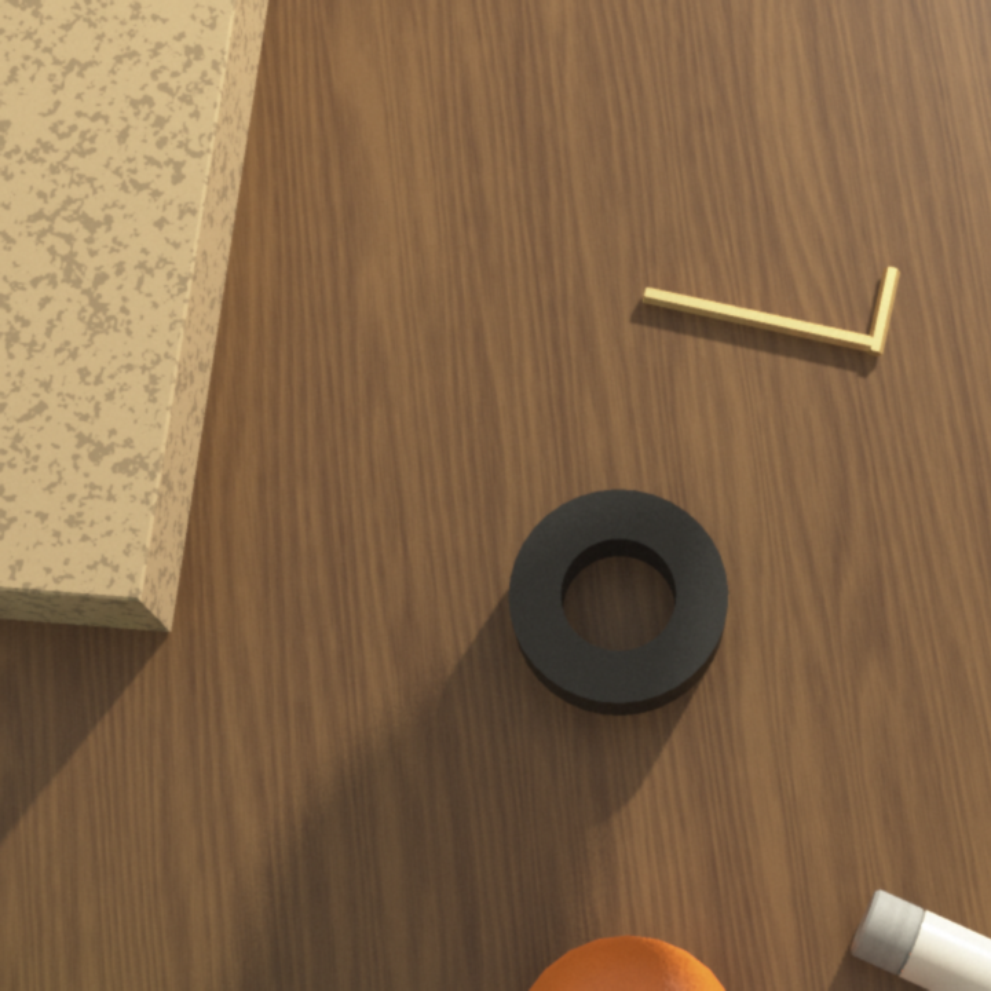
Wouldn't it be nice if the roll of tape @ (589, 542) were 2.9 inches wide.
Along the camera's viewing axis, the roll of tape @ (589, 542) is 22.2 inches out.
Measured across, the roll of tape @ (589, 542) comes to 2.4 inches.
